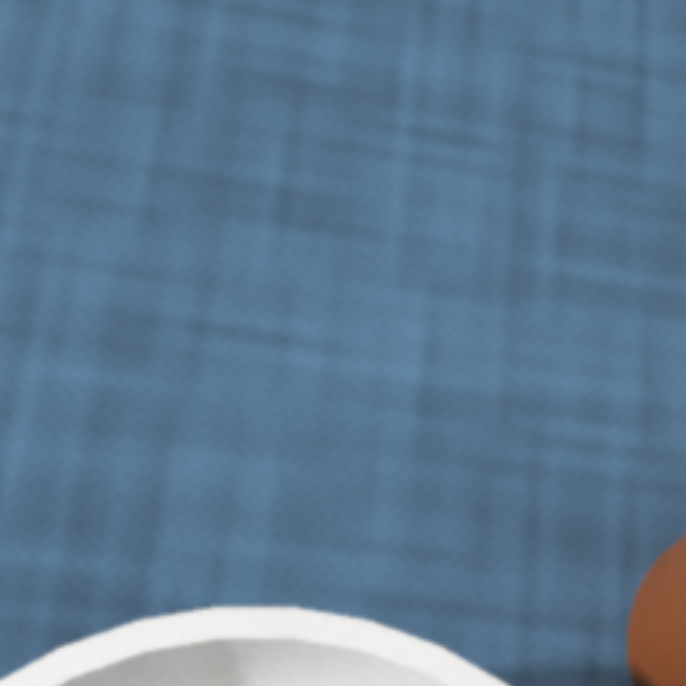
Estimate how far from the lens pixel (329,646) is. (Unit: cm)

The depth at pixel (329,646) is 15.1 centimetres.

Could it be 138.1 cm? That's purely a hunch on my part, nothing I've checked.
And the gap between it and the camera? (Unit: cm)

Pixel (329,646) is at a depth of 15.1 centimetres.

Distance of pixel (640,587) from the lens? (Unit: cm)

The z-distance from the camera to pixel (640,587) is 18.3 centimetres.

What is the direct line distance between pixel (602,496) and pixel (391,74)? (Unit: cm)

The straight-line distance between pixel (602,496) and pixel (391,74) is 6.7 centimetres.

